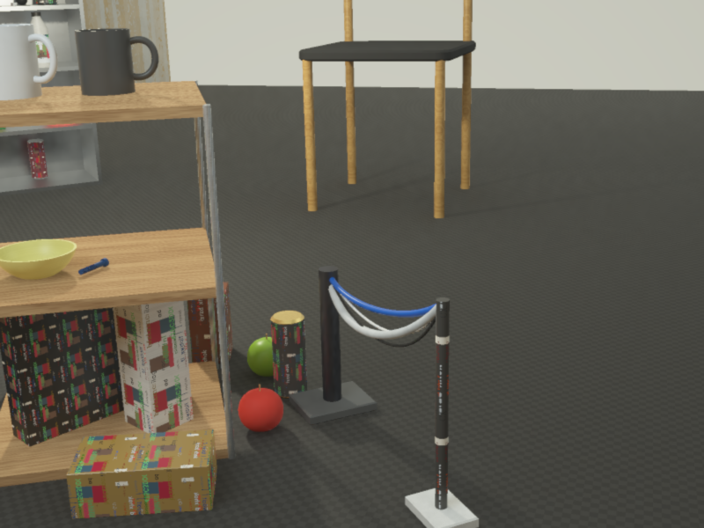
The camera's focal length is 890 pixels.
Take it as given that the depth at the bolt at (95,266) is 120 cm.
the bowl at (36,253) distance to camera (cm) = 123
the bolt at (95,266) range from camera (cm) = 120
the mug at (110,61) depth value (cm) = 117
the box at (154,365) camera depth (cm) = 121
